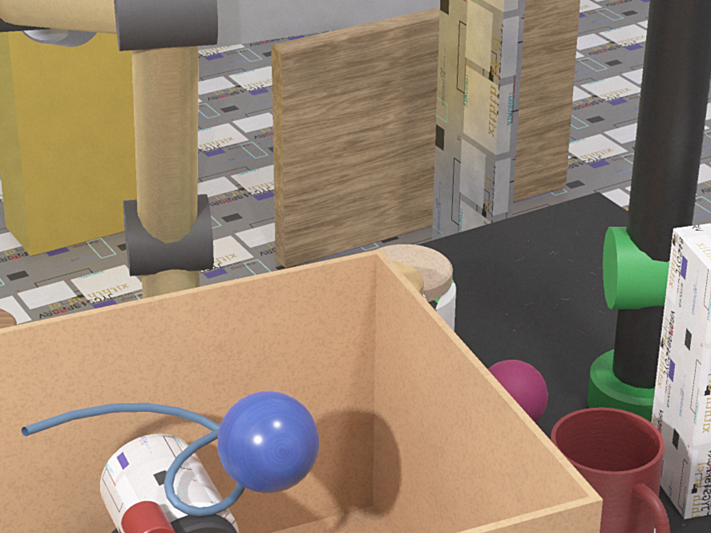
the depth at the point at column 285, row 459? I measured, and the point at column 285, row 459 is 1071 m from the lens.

About 1071 millimetres, going by the photo. Is 1071 m a typo?

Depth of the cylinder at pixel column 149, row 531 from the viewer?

1036 millimetres

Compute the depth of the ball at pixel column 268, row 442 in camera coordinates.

1068 millimetres

